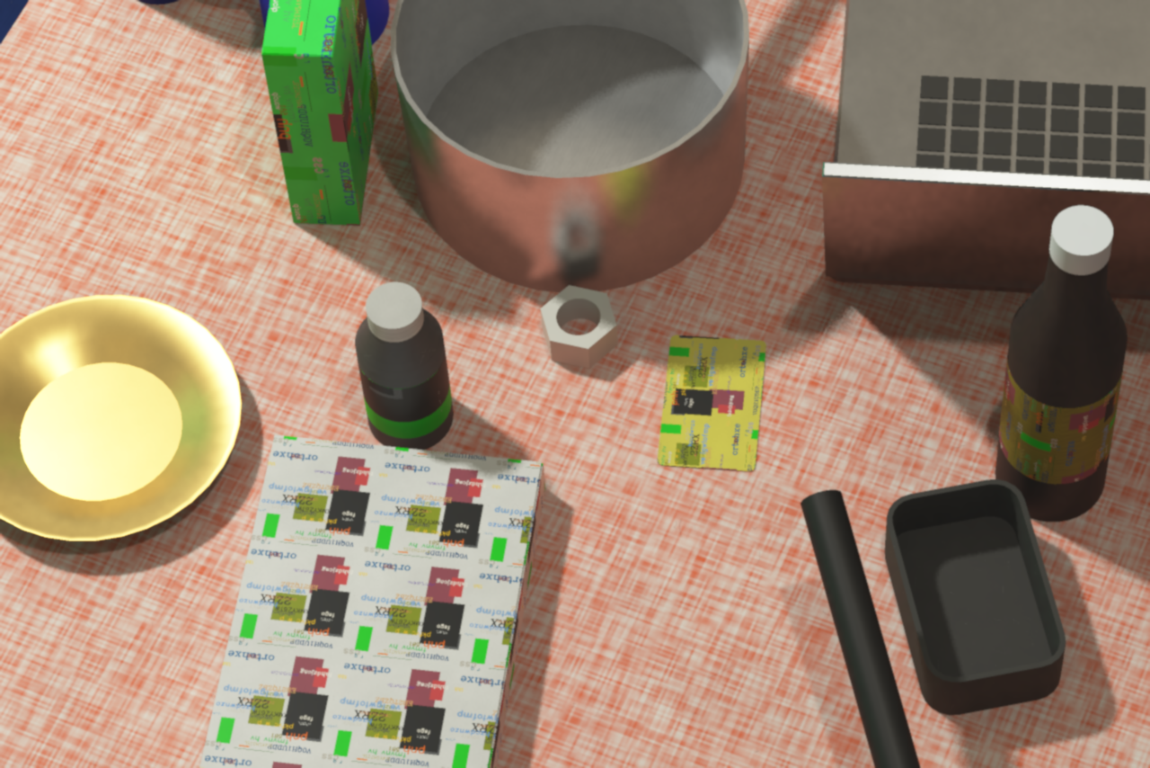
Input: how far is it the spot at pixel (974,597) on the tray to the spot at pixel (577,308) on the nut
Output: 0.9ft
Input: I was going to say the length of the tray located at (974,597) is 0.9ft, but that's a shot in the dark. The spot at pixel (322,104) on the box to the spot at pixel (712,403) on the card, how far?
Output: 0.9ft
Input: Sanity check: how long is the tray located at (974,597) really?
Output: 0.4ft
